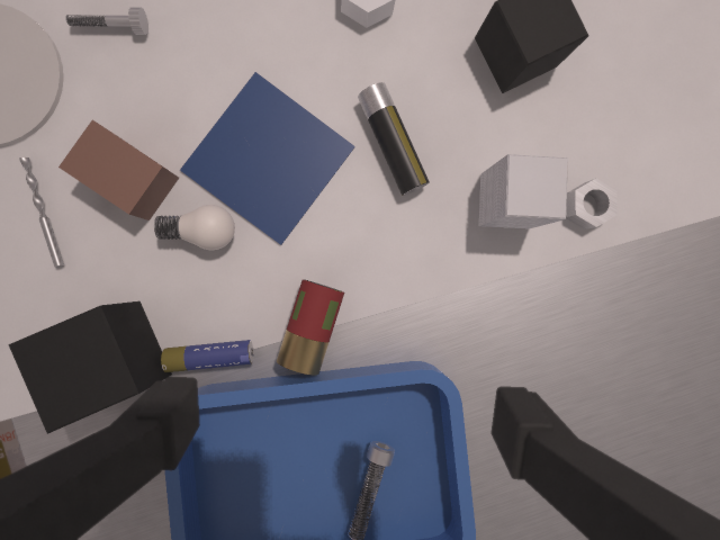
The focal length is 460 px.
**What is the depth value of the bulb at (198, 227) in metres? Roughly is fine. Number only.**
0.25

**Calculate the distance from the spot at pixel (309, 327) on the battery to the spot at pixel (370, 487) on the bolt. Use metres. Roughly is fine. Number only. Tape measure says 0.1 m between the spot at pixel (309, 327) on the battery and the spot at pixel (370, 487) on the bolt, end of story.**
0.1

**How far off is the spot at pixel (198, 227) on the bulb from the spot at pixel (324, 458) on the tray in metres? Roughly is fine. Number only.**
0.15

